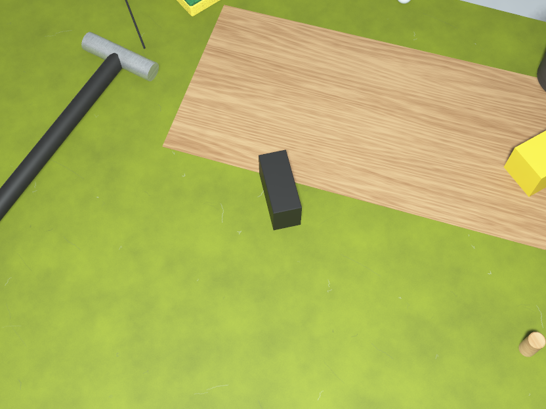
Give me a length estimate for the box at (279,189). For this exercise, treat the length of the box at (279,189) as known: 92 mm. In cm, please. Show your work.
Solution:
Real size ~ 9.2 cm (your figure)
Answer: 9.2 cm
